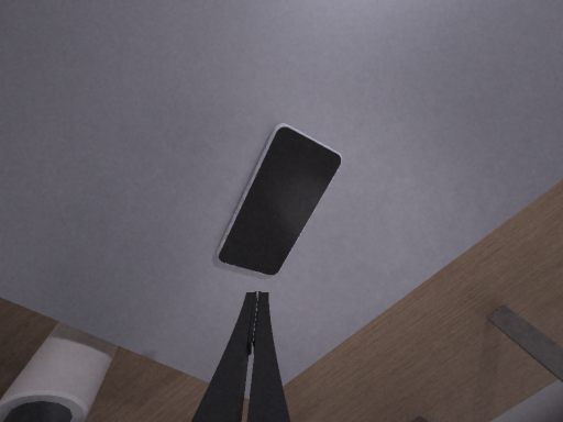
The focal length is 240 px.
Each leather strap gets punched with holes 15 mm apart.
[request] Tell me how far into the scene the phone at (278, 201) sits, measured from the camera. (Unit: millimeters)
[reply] 234 mm.
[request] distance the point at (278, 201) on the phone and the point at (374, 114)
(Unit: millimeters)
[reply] Just about 123 mm.
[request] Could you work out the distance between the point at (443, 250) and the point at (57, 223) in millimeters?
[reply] Approximately 437 mm.
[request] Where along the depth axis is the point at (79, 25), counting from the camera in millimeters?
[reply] Estimated at 159 mm.
